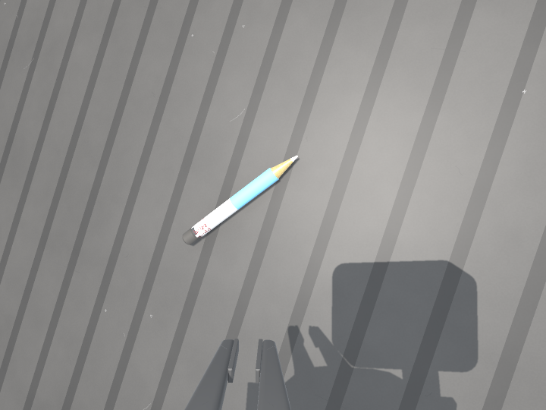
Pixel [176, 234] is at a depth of 9 in.
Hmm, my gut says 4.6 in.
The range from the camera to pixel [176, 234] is 9 in.
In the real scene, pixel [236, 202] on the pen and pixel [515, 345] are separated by 6.5 in, point to point.
